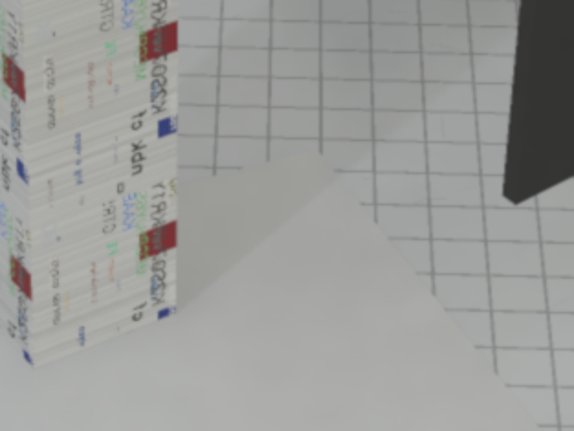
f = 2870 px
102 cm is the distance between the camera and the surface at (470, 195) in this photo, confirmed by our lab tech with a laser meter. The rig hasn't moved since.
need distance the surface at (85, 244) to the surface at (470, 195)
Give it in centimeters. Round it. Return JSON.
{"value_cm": 17}

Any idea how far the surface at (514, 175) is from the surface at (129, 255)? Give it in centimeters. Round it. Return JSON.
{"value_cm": 14}

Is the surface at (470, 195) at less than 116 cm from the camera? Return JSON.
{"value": true}

